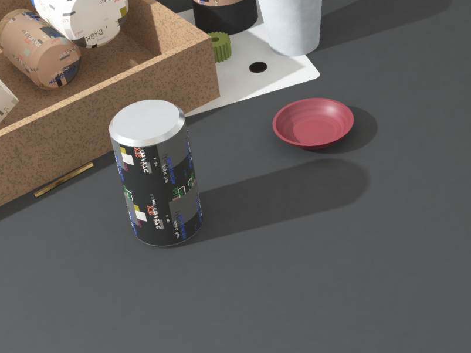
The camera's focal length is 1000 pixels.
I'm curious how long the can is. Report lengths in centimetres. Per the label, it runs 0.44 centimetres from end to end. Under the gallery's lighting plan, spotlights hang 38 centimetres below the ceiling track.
0.44 centimetres can't be right. It looks like about 13.3 centimetres.
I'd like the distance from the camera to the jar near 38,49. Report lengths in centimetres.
Roughly 108.9 centimetres.
